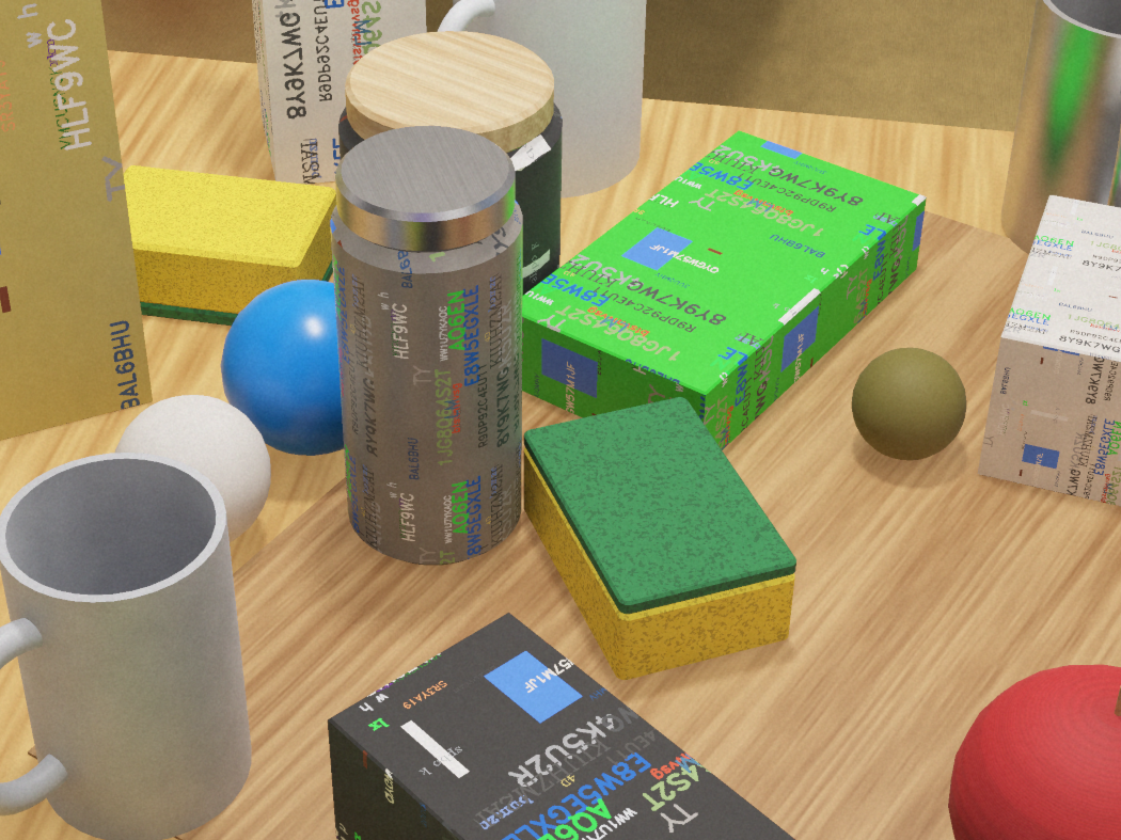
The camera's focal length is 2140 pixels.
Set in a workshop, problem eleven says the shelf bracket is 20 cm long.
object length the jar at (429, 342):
15.7 cm
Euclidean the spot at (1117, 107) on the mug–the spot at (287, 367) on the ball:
35.6 cm
